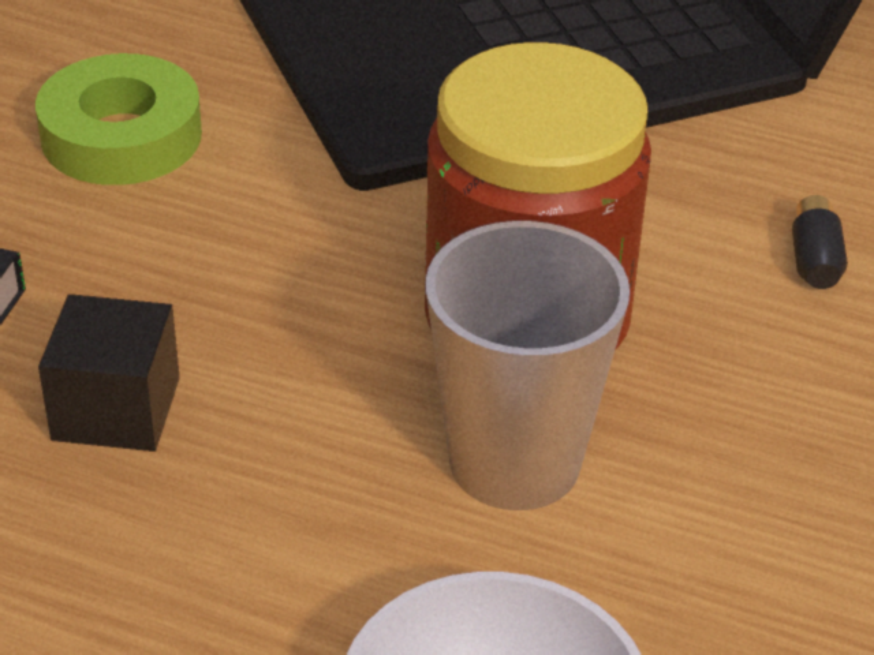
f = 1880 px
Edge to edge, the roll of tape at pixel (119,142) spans 6.6 centimeters.
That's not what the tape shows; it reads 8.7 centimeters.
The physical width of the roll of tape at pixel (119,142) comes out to 8.7 centimeters.
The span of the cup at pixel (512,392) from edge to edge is 7.7 centimeters.
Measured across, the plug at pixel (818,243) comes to 2.5 centimeters.
